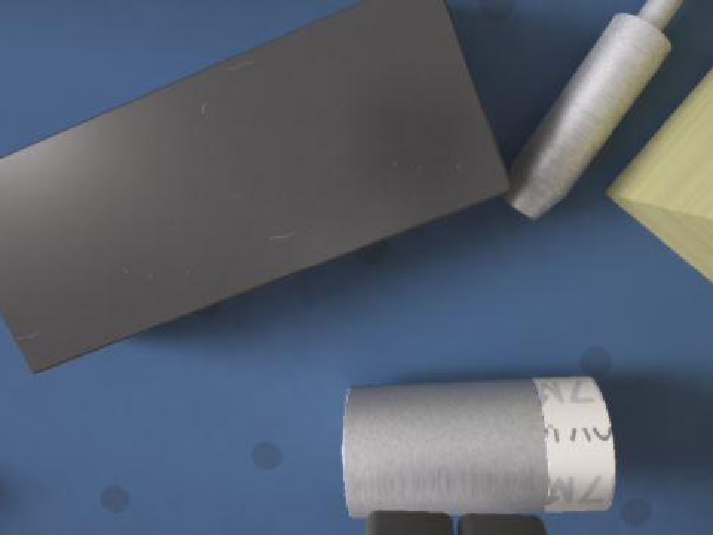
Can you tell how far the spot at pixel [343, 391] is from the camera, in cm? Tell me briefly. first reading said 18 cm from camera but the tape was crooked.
It's roughly 13.1 cm from the lens.
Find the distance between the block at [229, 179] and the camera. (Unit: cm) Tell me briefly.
10.2 cm, roughly.
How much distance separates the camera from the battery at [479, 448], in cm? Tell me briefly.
10.5 cm from the camera.
